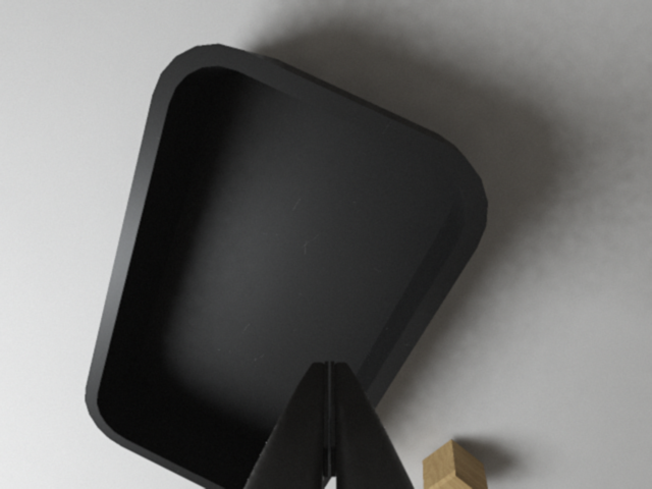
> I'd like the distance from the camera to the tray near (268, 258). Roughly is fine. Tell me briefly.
Around 21 centimetres.
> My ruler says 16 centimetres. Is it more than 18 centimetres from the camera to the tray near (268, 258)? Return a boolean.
False
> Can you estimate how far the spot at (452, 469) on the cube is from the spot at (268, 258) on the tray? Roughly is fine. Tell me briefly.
11 centimetres
